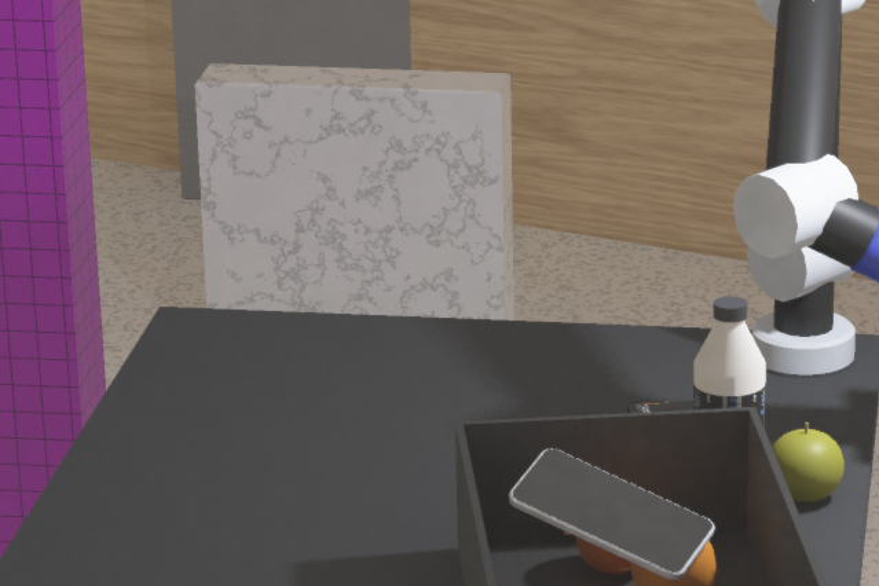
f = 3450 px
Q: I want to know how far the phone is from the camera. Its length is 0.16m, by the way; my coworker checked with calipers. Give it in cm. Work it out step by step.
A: True size = 16.0 cm (given)
Edge pixels: (525, 473), (697, 553)
Size in the image = √((697 - 525)² + (553 - 473)²) = 190 px
Depth = focal length × true size / size in the image = 3450 × 16.0 / 190 = 290.5 cm
